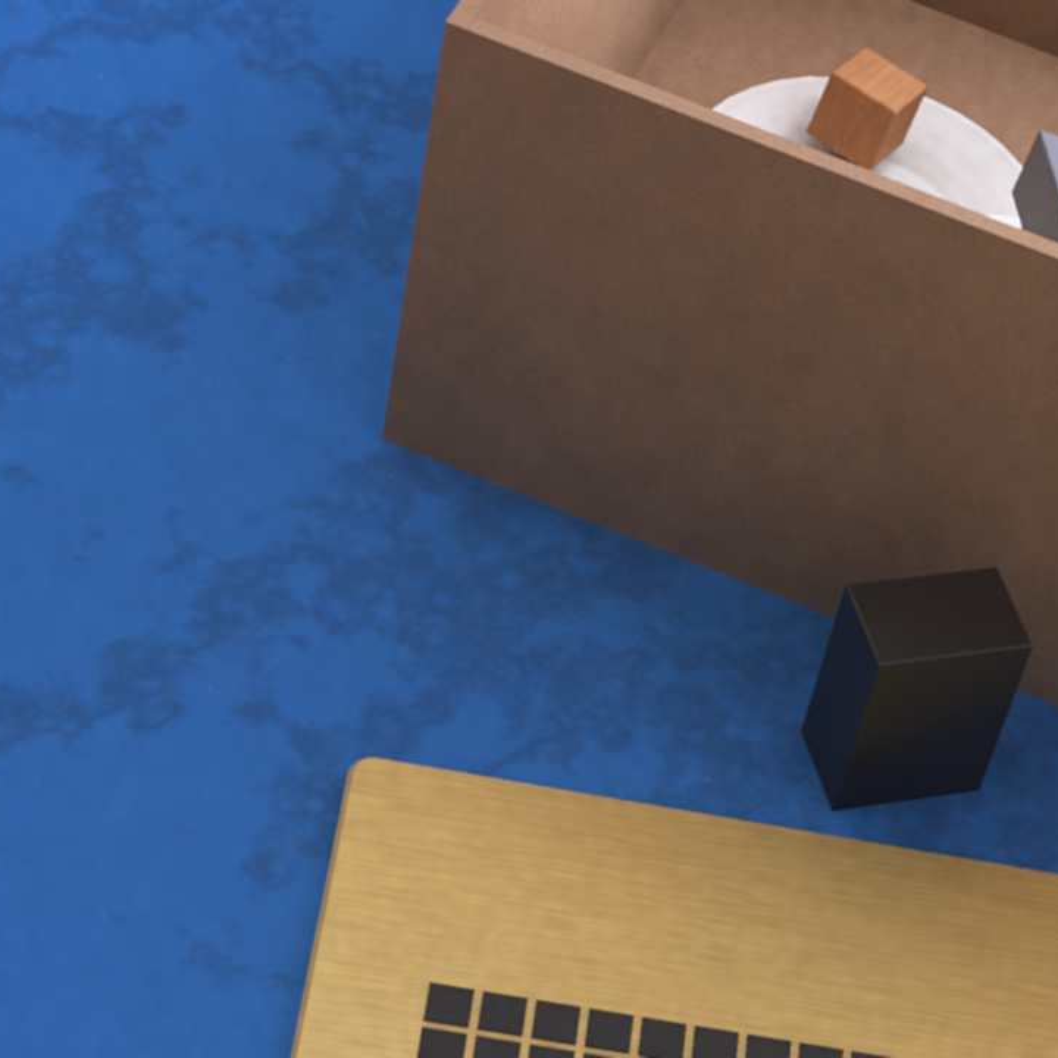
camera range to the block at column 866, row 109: 1.53m
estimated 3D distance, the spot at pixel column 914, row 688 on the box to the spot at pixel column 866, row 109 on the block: 0.36m
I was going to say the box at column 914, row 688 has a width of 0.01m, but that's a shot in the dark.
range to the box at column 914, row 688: 1.27m
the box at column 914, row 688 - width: 0.08m
